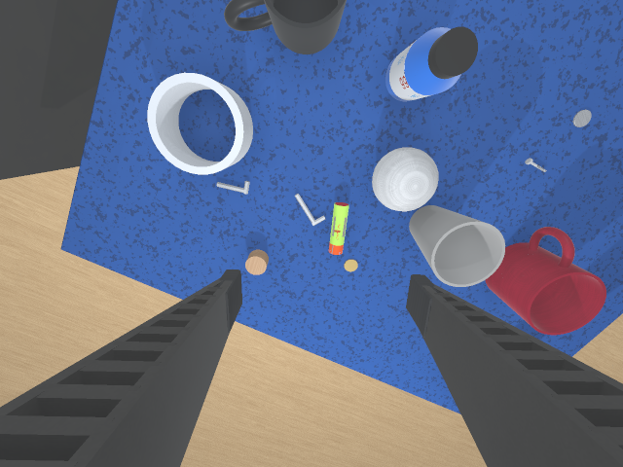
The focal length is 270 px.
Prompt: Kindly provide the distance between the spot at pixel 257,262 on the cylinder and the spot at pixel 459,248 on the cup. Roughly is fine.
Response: 0.24 m

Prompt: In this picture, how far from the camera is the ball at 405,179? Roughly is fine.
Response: 0.26 m

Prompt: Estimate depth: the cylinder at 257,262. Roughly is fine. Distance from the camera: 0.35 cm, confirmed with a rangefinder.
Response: I think there's been a mix-up: it looks like 0.35 m, not 0.35 cm.

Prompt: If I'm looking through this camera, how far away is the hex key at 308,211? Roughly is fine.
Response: 0.34 m

